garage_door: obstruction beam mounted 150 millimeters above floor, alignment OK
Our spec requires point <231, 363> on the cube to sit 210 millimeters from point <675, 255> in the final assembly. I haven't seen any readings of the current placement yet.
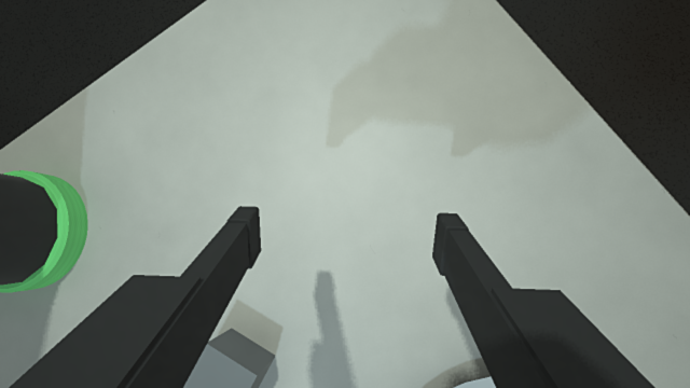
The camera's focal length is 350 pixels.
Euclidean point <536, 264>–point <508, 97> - 118 millimeters
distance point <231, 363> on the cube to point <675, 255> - 289 millimeters
